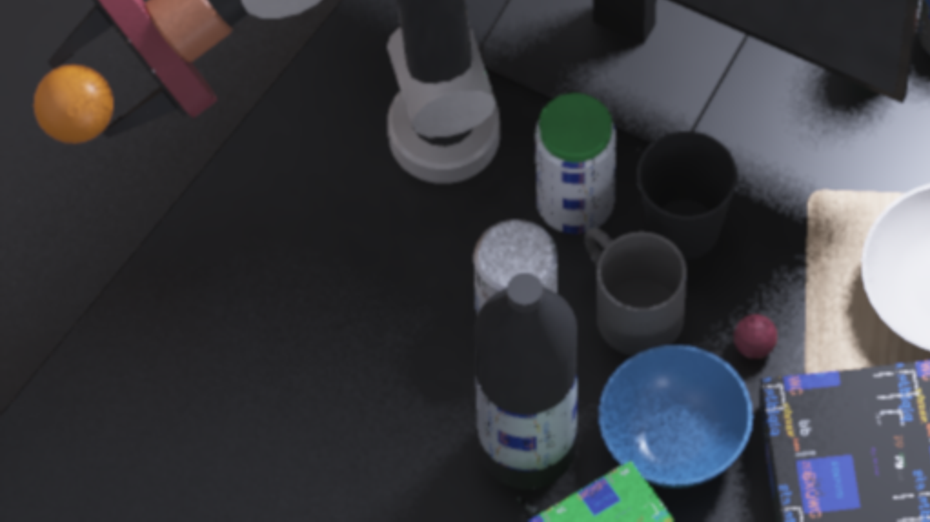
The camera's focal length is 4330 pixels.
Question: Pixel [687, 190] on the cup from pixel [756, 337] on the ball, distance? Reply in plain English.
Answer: Somewhere around 0.17 m.

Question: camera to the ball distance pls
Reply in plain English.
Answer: 3.93 m from the camera.

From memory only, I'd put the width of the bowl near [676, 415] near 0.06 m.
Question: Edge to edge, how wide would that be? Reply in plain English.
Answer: 0.14 m or so.

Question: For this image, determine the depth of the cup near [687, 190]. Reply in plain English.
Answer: I'd say 4.03 m.

